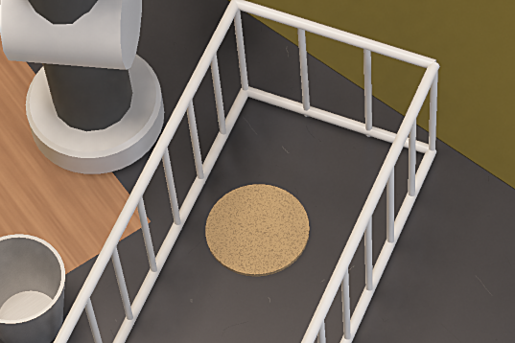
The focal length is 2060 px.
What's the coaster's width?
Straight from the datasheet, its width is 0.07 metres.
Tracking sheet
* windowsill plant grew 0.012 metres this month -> 0.07 metres
